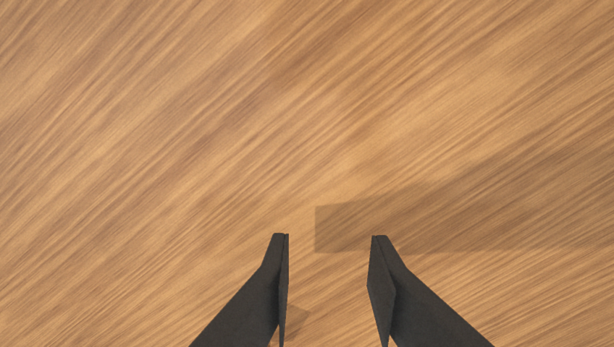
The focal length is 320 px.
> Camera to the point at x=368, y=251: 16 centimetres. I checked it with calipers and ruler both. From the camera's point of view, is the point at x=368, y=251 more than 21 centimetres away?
No.
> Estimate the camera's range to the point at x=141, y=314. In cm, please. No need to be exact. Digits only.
18
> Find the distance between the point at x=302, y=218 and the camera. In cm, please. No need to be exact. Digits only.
15
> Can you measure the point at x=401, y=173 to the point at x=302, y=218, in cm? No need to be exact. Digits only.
5
